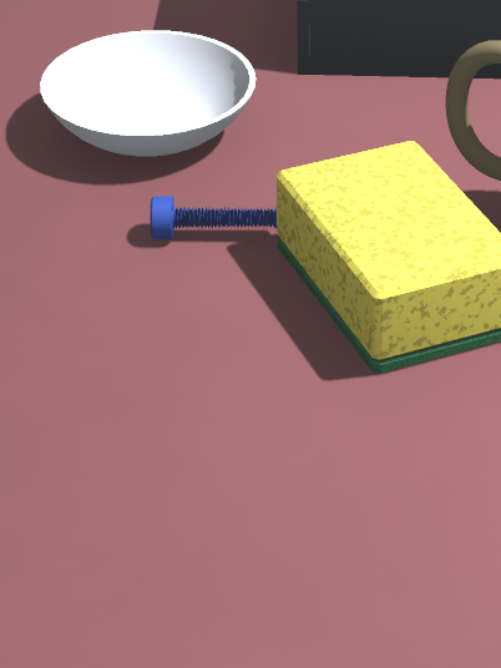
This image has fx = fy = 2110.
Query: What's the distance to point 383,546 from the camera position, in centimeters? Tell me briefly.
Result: The camera is separated from point 383,546 by 76.9cm.
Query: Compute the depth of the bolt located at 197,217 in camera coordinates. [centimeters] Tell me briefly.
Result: The distance between the lens and the bolt located at 197,217 is 92.7cm.
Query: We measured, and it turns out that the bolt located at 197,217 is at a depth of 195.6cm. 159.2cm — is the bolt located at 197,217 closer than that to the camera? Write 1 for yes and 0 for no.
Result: 0
